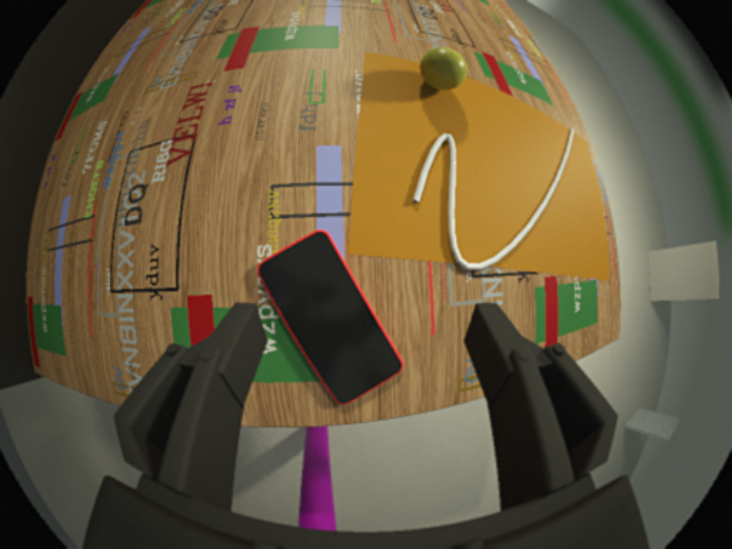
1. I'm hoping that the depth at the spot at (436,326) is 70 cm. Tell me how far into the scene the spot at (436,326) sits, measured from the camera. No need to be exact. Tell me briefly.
Estimated at 22 cm.
